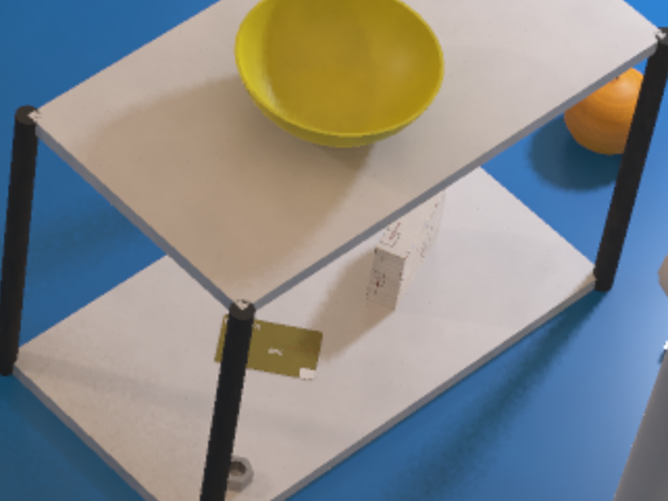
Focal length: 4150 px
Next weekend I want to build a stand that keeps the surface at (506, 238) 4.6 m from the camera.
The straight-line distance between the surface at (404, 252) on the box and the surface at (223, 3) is 0.3 m.
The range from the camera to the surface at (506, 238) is 3.6 m.
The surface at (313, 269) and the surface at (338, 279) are 0.4 m apart.
